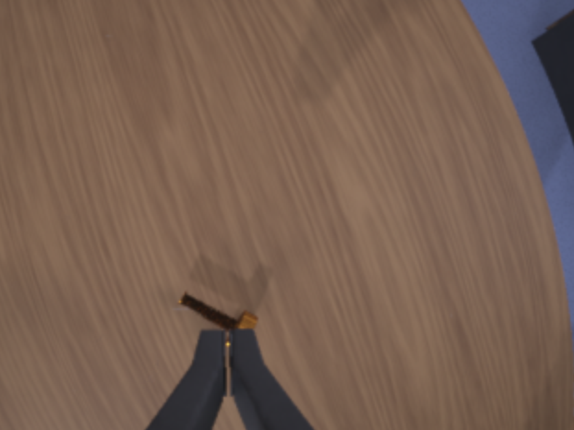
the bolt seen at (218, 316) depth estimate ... 21 cm
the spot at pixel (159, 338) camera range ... 22.1 cm
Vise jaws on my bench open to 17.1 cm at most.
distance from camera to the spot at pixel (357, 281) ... 23.3 cm
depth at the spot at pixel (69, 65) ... 21.2 cm
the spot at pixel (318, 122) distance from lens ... 22.9 cm
